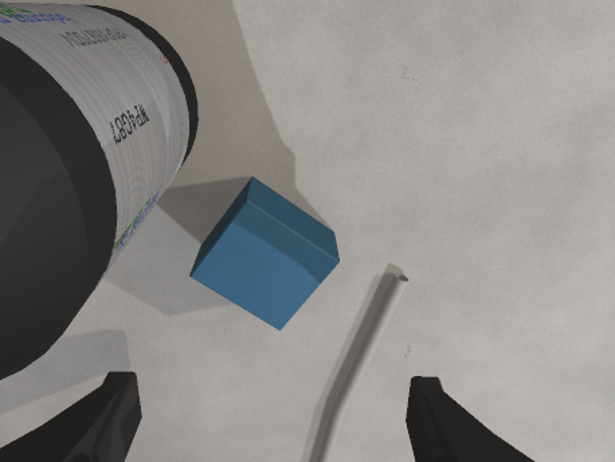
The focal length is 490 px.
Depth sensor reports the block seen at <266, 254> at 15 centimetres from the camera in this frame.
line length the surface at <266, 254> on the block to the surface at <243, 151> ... 3.5 centimetres
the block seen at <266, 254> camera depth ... 15 centimetres
